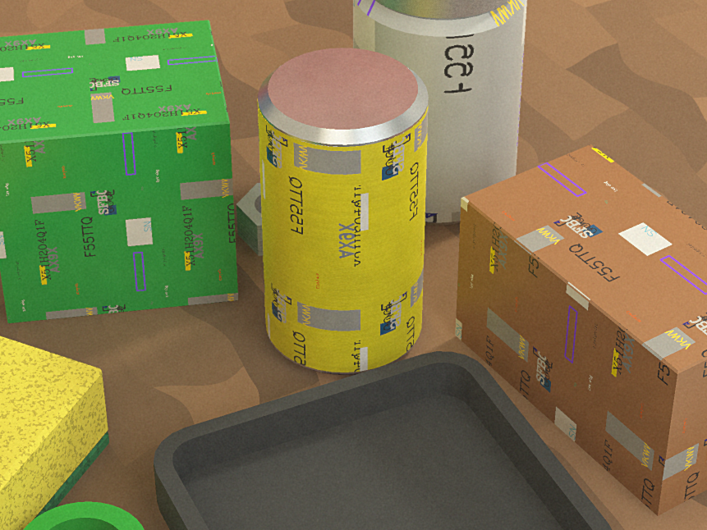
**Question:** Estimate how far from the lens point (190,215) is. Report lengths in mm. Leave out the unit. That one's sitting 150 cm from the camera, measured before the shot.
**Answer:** 1500

